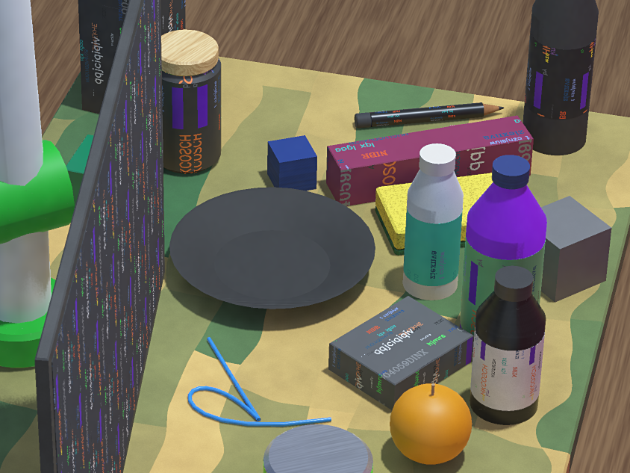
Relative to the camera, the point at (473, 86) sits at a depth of 3.9 m.
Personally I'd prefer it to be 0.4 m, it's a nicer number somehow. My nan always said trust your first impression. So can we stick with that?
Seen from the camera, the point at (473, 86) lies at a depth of 3.9 m.
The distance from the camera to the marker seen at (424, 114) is 2.5 m.
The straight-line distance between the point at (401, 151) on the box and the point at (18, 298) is 0.4 m.
